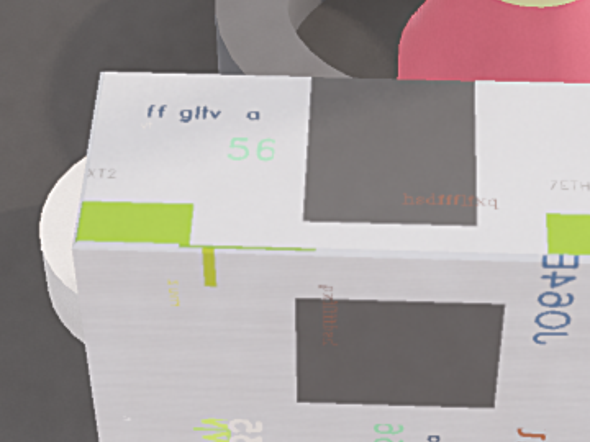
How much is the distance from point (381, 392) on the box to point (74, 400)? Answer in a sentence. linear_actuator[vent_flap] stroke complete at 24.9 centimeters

It's about 18.8 centimeters.

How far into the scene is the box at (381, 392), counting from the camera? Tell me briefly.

Looks like 30.4 centimeters.

